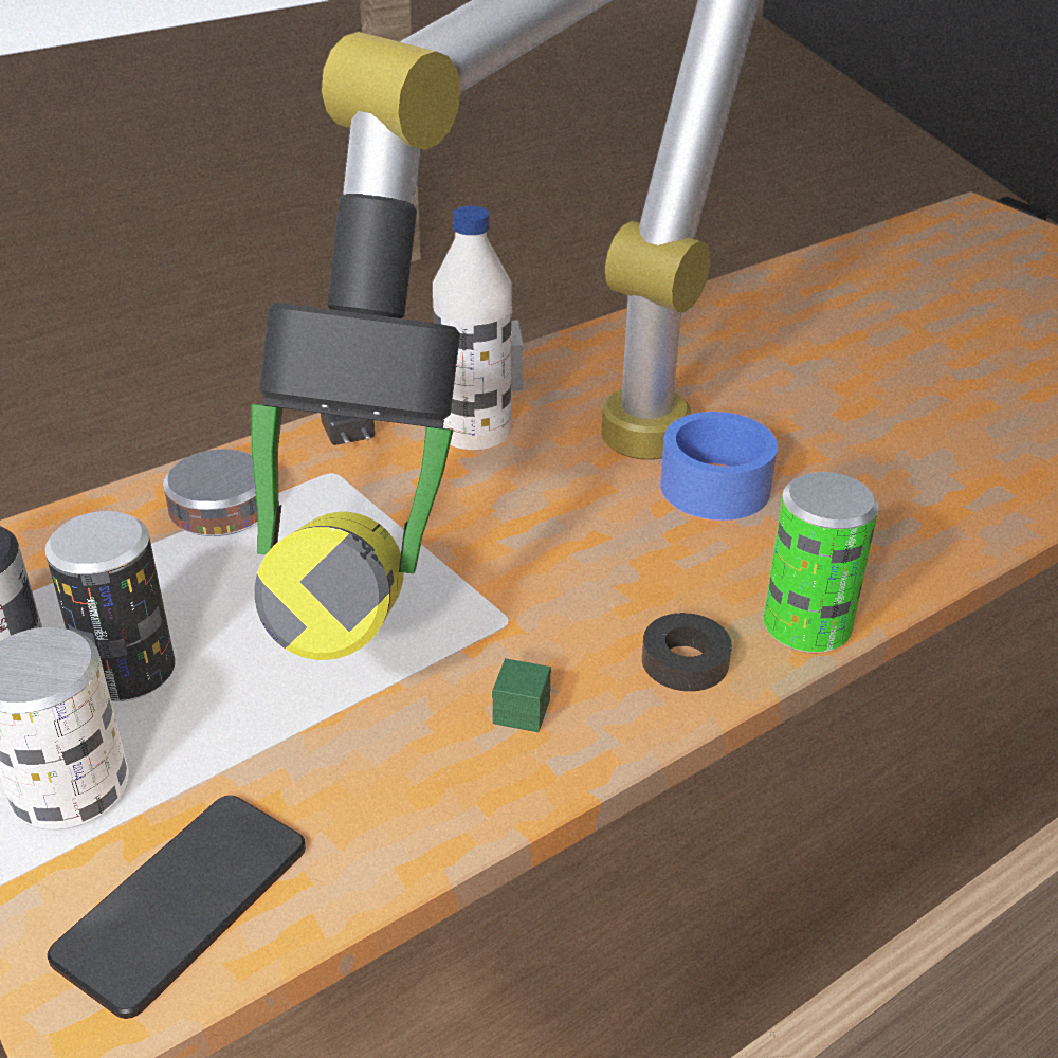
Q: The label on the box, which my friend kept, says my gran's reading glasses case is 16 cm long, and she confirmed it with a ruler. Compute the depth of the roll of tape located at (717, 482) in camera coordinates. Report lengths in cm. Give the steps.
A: Actual size: about 9.2 cm
Opposite edges: (662, 459), (773, 472)
Apparent size = sqrt((773 - 662)^2 + (472 - 459)^2) = 112 px
Focal length: about 1280 px
Distance from the camera = focal length * actual size / apparent size = 1280 * 9.2 / 112 = 105.1 cm
